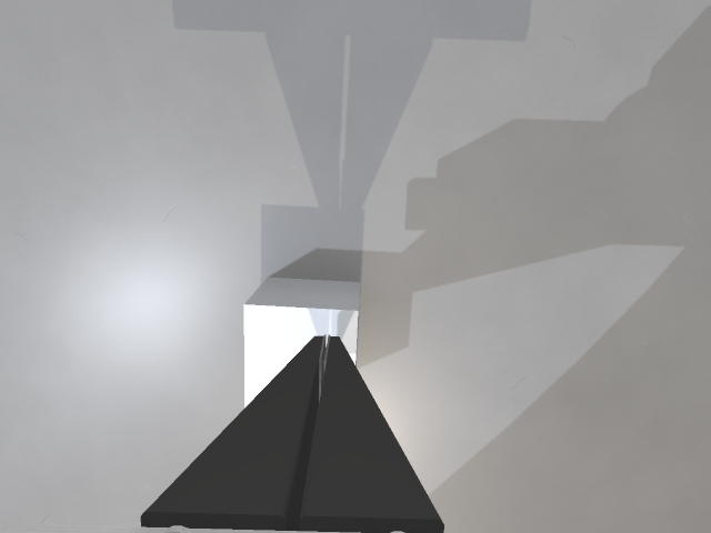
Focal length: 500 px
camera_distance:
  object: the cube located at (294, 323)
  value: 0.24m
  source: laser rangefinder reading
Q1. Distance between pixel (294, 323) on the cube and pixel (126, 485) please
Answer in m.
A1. 0.188

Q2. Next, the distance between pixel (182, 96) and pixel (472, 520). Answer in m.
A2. 0.312

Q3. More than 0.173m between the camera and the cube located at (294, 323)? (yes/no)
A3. yes

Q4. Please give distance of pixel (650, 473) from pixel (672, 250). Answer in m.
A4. 0.142

